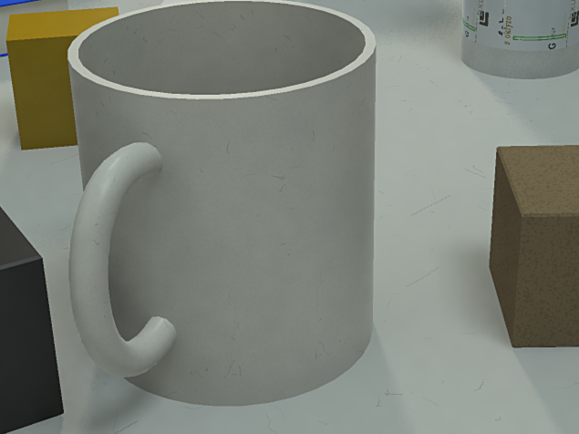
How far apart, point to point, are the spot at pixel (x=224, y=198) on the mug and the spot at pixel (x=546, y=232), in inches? 4
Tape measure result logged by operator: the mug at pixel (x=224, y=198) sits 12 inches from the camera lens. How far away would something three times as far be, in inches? 36
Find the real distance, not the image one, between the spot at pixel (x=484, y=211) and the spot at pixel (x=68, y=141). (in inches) 7.3
